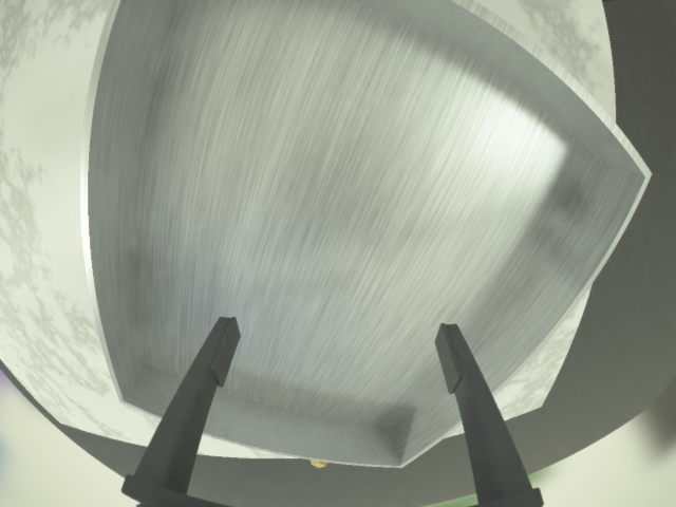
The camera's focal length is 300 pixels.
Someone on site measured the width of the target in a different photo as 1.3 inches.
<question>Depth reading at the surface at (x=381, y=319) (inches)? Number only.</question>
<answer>6.4</answer>
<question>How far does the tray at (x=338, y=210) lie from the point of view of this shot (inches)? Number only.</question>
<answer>5.2</answer>
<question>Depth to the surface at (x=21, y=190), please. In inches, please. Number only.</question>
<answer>4.6</answer>
